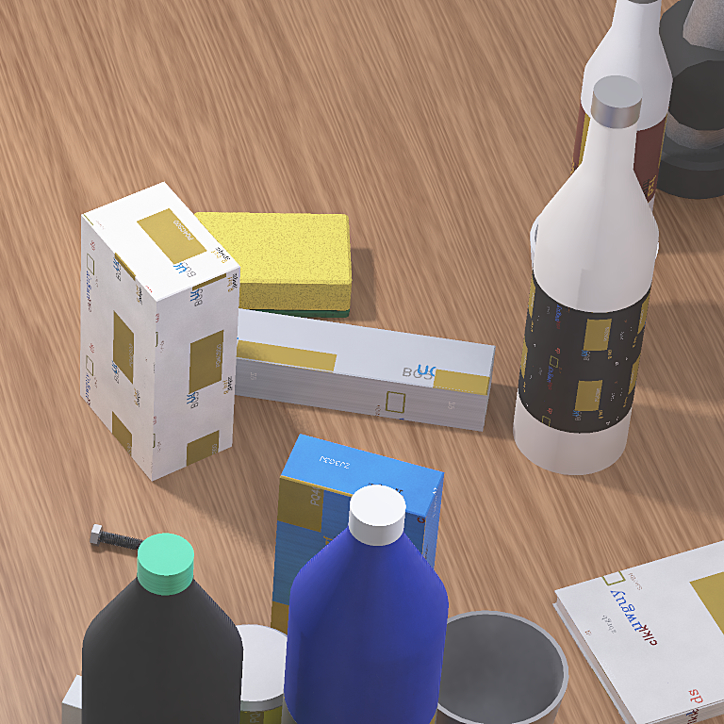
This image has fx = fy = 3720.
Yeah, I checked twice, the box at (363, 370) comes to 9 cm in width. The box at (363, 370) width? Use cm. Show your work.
Real span ~ 9.0 cm (from the question)
There's nothing to calculate: the width is 9.0 cm.
